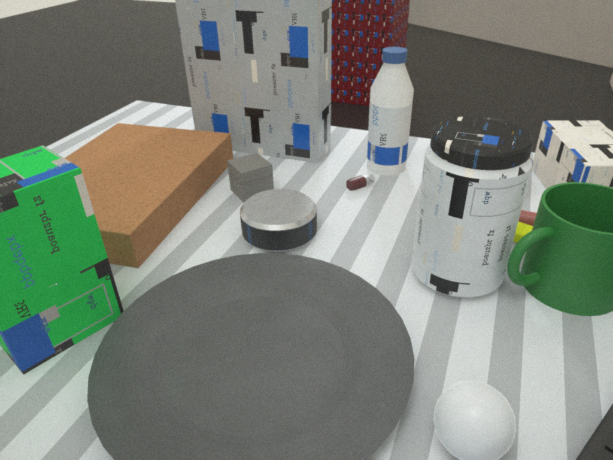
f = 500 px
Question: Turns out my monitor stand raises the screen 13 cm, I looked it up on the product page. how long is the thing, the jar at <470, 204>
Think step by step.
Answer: Distance ≈ 45.3 cm
Opposite edges: (444, 294), (489, 117)
Apparent span = √((489 − 444)² + (294 − 117)²) = 183 px
Physical span = distance × apparent span / focal length = 45.3 × 183 / 500 = 16.6 cm
